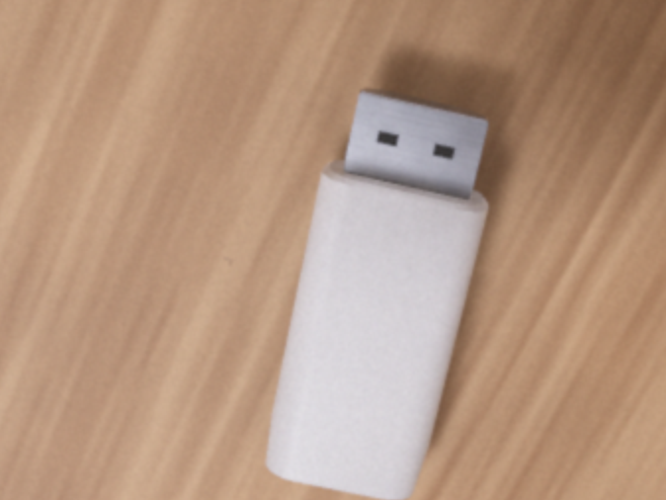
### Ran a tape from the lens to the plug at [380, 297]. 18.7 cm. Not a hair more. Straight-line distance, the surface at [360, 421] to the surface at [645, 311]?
4.9 cm.

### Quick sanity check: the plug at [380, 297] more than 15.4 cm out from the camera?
Yes.

